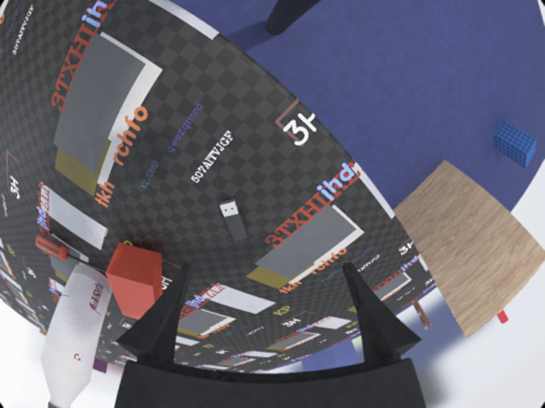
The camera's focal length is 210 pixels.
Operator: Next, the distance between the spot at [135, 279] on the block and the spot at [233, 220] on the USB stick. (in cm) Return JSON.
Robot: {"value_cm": 10.9}
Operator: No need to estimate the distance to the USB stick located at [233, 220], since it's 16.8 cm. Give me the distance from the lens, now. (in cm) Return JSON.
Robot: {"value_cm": 16.8}
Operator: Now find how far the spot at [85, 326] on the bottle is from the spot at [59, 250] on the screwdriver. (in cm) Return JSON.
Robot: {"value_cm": 9.5}
